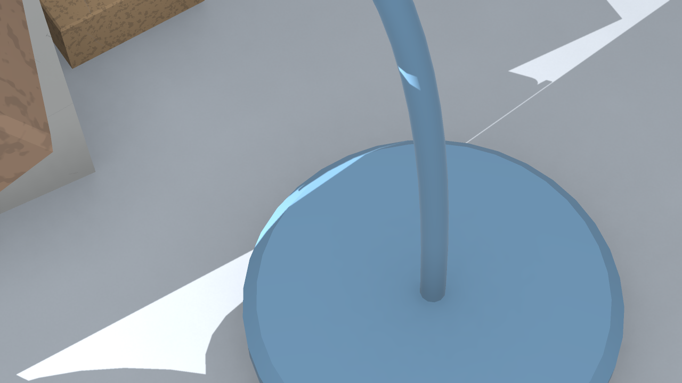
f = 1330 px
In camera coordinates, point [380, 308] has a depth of 44.4 cm.
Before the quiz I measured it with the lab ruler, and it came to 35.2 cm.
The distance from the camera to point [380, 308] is 35.2 cm.
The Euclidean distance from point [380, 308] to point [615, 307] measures 6.2 cm.
